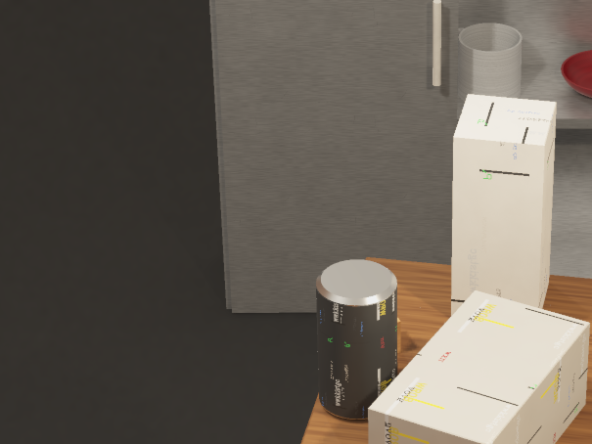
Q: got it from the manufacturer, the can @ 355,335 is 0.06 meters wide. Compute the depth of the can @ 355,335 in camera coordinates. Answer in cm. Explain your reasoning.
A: True size = 6.0 cm (your figure)
Endpoints: (317, 339), (396, 339)
Apparent size = 396 − 317 = 79 px
Focal length ≈ 2390 px
Distance from the camera = focal length × true size / apparent size = 2390 × 6.0 / 79 = 181.5 cm
